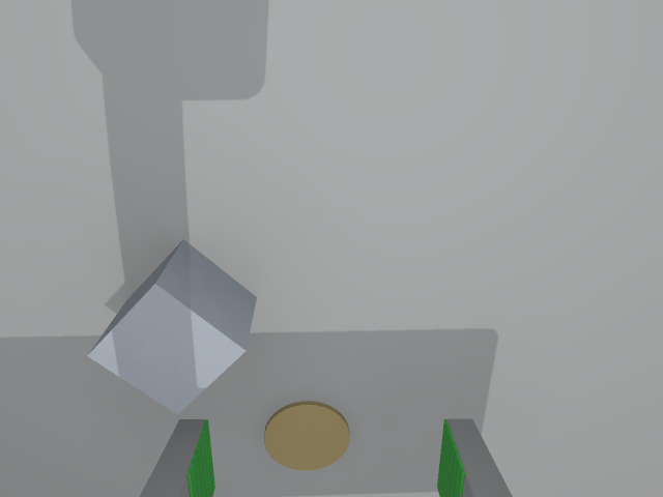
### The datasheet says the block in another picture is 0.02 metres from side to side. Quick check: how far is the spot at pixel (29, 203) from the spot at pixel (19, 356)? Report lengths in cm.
About 4.5 cm.

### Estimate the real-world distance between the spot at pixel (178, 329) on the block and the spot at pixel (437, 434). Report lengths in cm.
About 8.9 cm.

